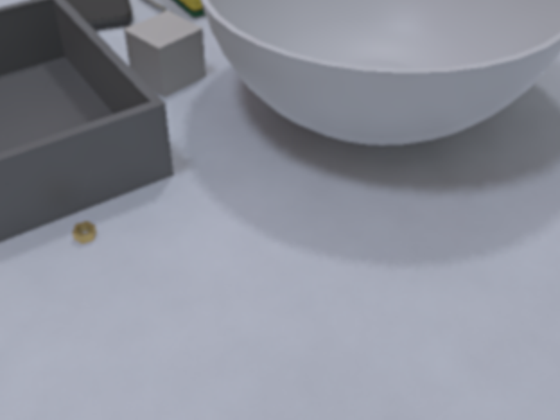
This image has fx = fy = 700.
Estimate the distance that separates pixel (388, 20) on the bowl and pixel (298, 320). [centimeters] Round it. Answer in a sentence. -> Taking depth into account, pixel (388, 20) on the bowl and pixel (298, 320) are 24 cm apart.
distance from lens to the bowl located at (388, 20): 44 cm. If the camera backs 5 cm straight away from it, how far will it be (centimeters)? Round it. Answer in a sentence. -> That would be 49 cm.
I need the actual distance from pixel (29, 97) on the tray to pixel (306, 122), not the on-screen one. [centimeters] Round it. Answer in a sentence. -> Between pixel (29, 97) on the tray and pixel (306, 122), the distance is 17 cm.
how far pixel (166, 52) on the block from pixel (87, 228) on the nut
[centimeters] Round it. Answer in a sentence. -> The straight-line distance between pixel (166, 52) on the block and pixel (87, 228) on the nut is 12 cm.
